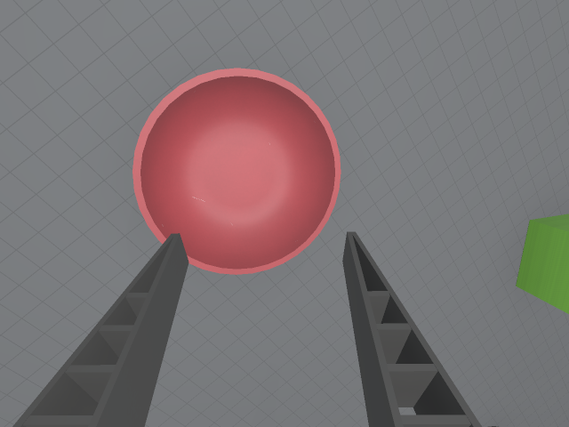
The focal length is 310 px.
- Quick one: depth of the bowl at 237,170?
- About 16.2 cm.
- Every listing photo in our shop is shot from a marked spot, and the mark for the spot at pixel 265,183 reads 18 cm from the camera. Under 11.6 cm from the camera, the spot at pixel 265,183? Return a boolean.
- False
